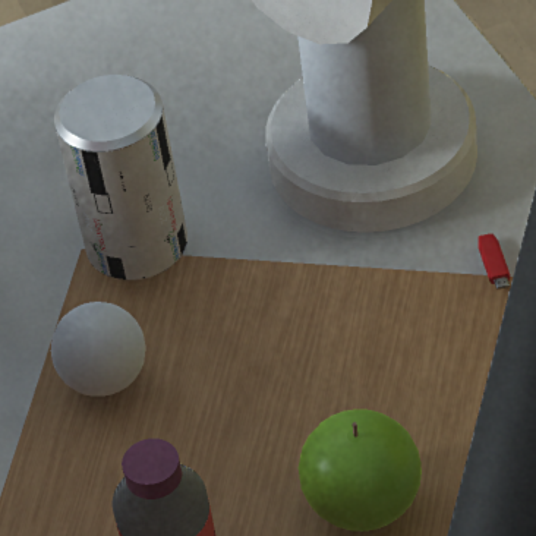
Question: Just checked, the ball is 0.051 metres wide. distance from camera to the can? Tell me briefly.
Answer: 1.138 metres from the camera.

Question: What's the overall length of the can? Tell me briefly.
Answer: 0.121 metres.

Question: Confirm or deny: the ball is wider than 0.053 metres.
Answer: No

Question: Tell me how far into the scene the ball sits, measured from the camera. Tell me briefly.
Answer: The depth is 1.115 metres.

